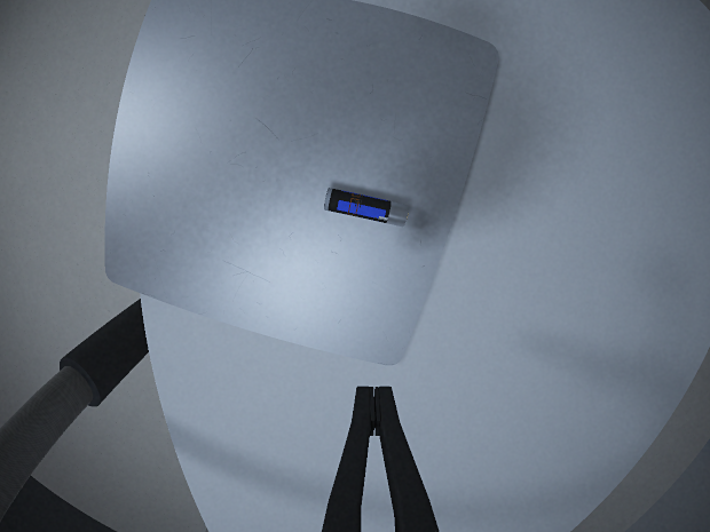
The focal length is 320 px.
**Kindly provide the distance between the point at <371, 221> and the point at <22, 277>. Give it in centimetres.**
219.4 cm

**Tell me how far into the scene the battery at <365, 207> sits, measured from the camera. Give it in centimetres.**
24.3 cm

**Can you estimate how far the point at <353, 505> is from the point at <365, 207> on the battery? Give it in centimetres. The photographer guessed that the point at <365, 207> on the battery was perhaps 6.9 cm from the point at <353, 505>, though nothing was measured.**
20 cm

